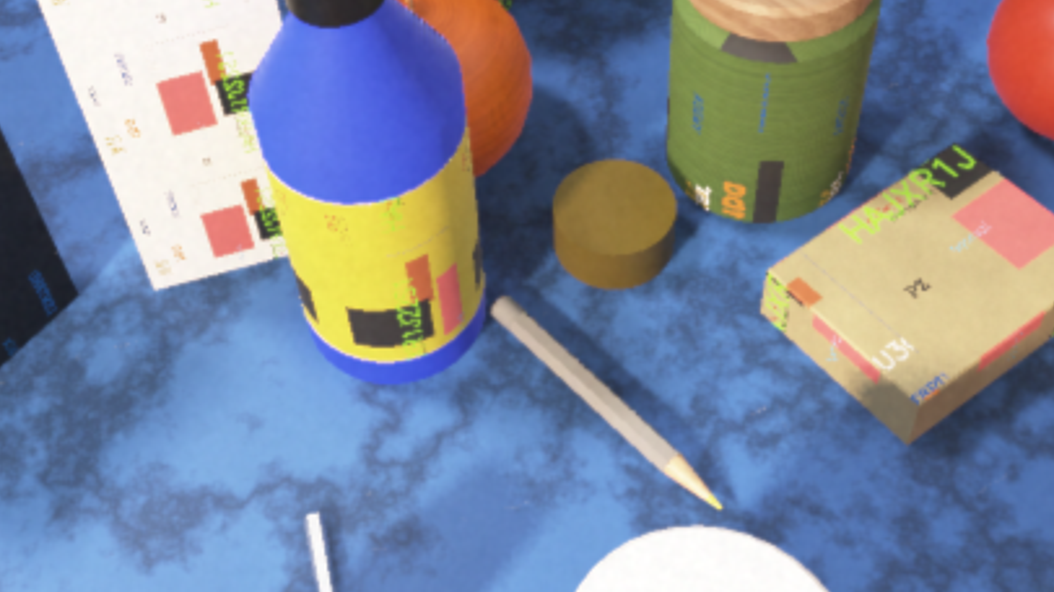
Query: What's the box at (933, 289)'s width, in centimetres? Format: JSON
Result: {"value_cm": 9.3}
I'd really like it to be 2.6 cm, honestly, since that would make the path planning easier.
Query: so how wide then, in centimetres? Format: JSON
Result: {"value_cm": 9.3}
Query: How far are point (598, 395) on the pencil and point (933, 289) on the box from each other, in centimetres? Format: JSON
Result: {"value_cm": 11.6}
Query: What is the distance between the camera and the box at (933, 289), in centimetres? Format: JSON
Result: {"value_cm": 49.6}
